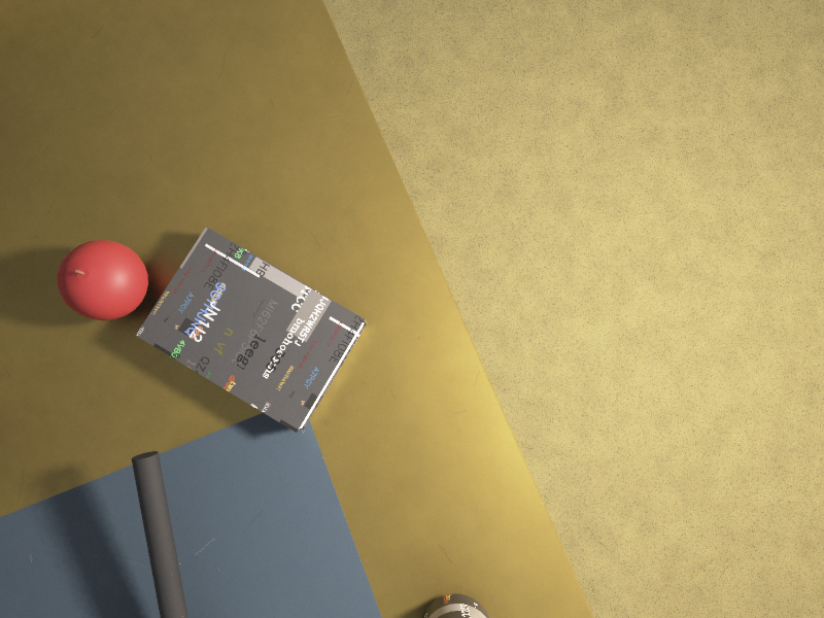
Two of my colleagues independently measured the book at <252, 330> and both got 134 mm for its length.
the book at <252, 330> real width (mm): 89
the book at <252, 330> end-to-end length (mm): 134
